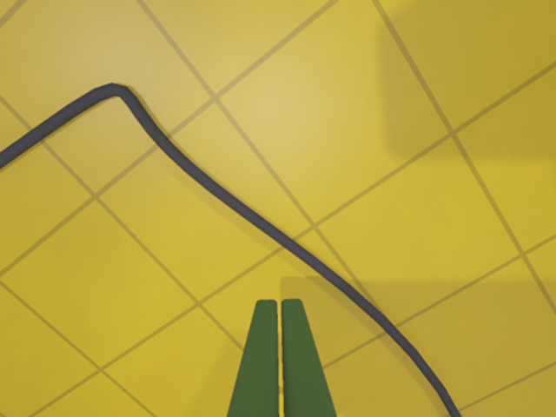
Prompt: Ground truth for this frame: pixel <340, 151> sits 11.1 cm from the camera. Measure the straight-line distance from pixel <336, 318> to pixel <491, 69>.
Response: 9.4 cm.

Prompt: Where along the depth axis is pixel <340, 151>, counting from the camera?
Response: 11.1 cm.

